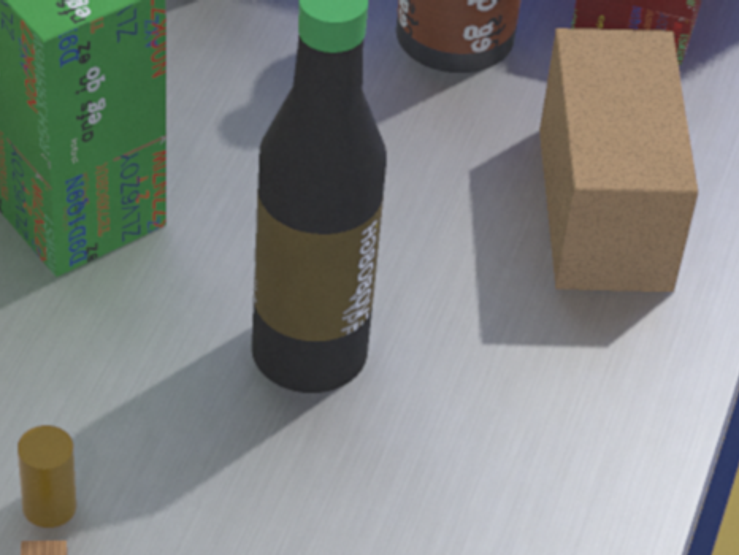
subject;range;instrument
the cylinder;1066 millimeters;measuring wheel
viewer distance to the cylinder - 1066 millimeters
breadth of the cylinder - 25 millimeters
